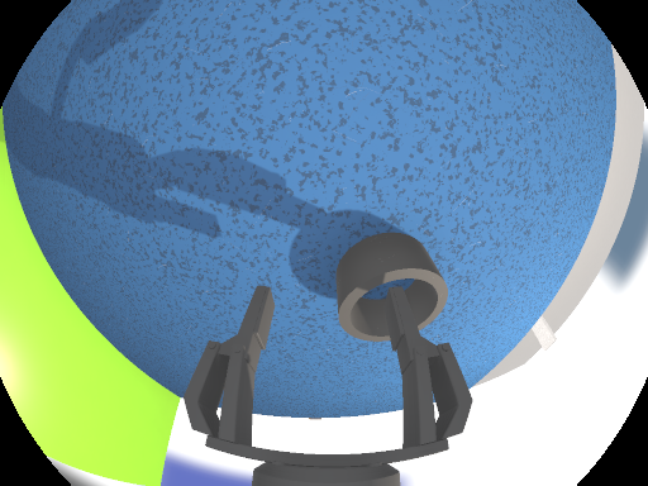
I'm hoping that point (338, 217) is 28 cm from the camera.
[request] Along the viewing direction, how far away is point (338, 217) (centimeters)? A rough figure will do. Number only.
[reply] 17
